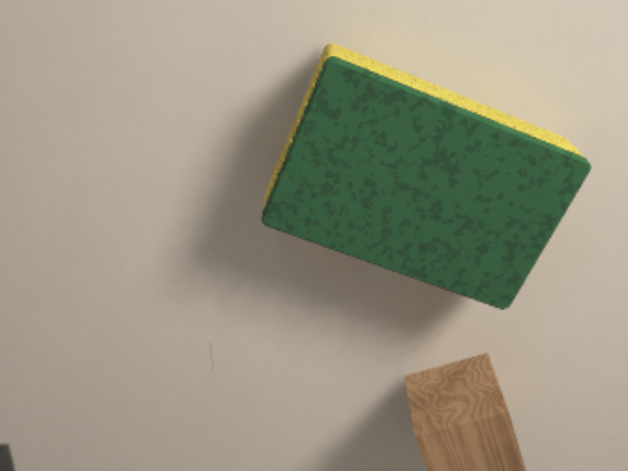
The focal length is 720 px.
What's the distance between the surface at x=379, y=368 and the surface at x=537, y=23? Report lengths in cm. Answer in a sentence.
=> In the real scene, the surface at x=379, y=368 and the surface at x=537, y=23 are separated by 16.7 centimeters, point to point.
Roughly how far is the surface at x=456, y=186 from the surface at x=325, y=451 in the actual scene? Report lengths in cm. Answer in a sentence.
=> A string stretched from the surface at x=456, y=186 to the surface at x=325, y=451 would measure 16.2 centimeters.
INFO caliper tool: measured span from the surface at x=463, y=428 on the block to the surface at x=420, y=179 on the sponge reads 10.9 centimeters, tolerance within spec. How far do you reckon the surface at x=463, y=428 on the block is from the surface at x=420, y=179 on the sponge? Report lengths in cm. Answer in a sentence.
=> Taking depth into account, the surface at x=463, y=428 on the block and the surface at x=420, y=179 on the sponge are 10.9 centimeters apart.
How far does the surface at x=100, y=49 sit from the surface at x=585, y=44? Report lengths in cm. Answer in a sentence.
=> Measured in 3D, the distance from the surface at x=585, y=44 to the surface at x=100, y=49 is 18.3 centimeters.
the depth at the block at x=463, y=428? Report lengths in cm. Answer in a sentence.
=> Along the camera's viewing axis, the block at x=463, y=428 is 29.9 centimeters out.
